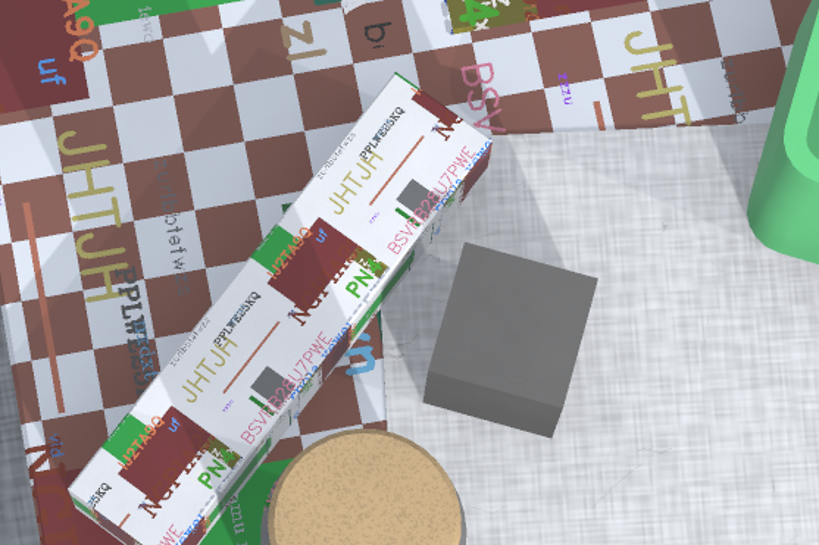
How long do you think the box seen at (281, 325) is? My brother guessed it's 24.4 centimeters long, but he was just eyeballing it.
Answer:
19.5 centimeters
